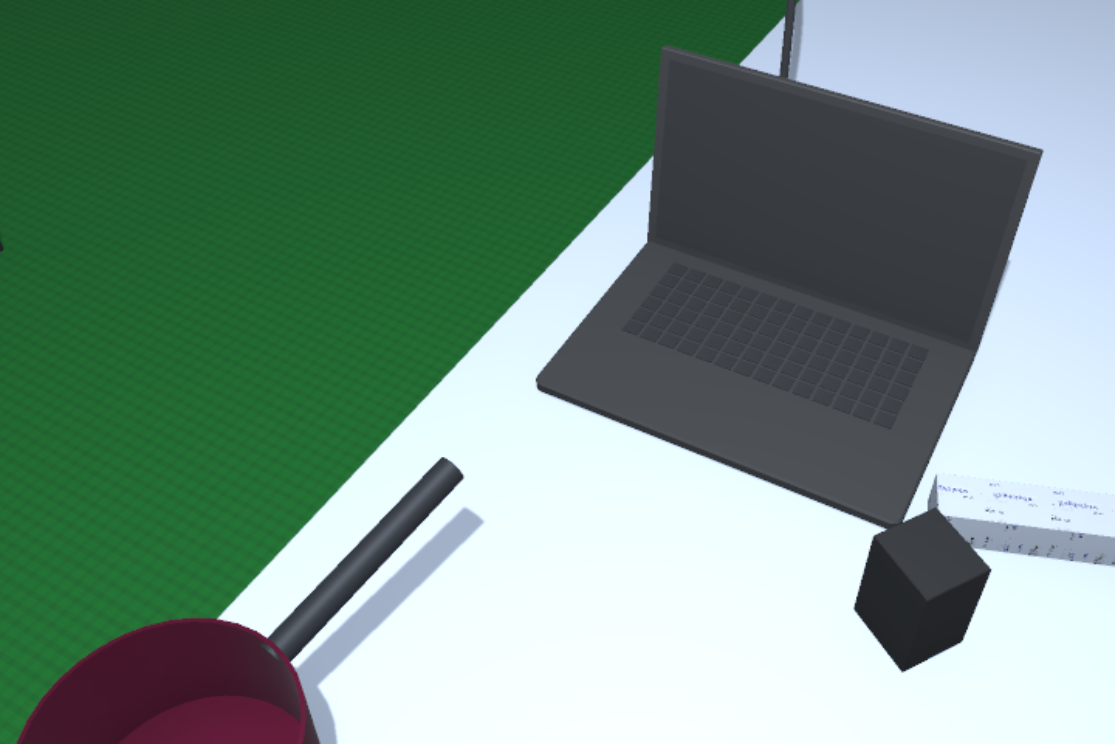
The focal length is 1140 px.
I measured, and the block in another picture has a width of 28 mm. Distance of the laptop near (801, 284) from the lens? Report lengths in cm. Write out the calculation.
Physical size ≈ 34.1 cm
Opposite edges: (650, 219), (979, 345)
Apparent size = √((979 − 650)² + (345 − 219)²) = 352 px
Depth = focal length × physical size / apparent size = 1140 × 34.1 / 352 = 110.4 cm
